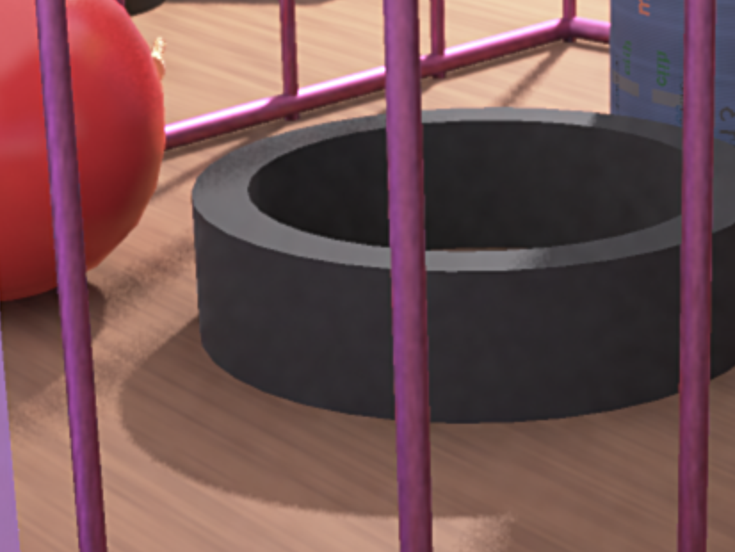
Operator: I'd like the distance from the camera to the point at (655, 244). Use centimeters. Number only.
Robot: 36.1
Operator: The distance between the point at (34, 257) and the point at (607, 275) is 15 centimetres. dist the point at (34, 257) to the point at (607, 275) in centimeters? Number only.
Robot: 15
